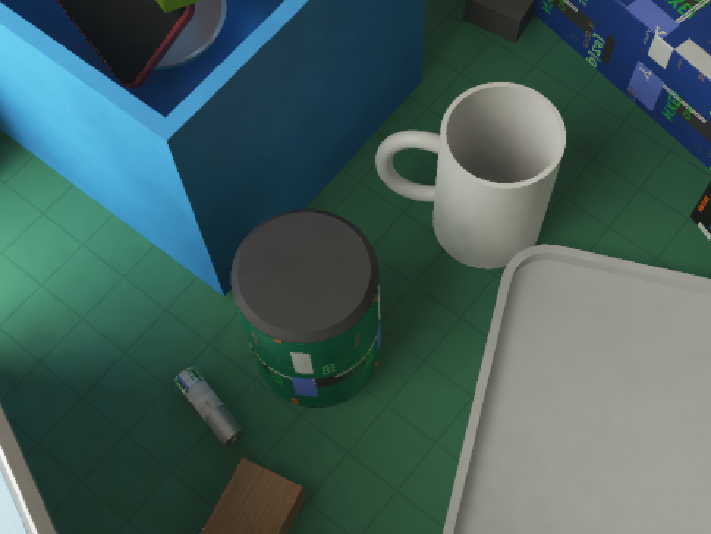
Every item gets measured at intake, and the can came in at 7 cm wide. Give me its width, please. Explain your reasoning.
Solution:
True size = 7.0 cm (as stated)
So the width is 7.0 cm.
